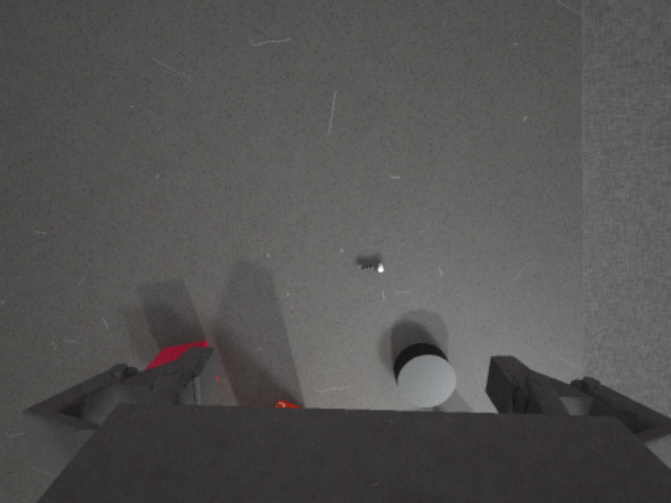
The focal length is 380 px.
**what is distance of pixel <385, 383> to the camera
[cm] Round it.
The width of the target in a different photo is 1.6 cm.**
The depth is 36 cm.

